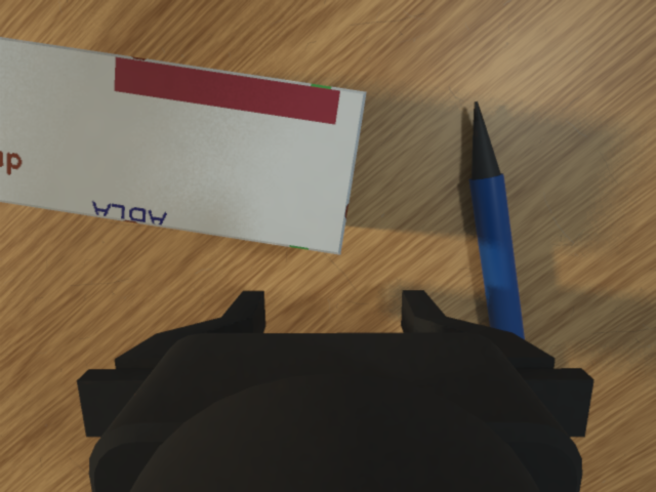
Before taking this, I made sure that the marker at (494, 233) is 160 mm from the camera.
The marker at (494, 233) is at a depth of 160 mm.
